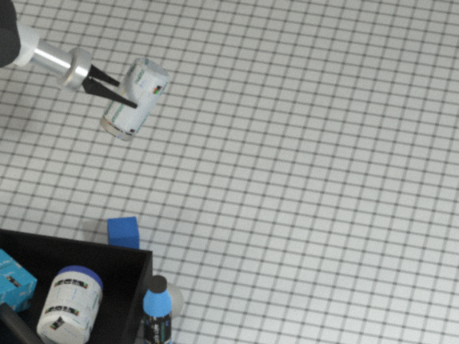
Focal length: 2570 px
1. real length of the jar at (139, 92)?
0.14 m.
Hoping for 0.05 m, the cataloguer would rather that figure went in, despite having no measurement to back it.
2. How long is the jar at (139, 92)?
0.14 m.
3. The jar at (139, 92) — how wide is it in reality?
0.07 m.
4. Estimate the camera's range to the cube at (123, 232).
4.32 m.
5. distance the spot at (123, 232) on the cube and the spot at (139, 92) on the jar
0.24 m.
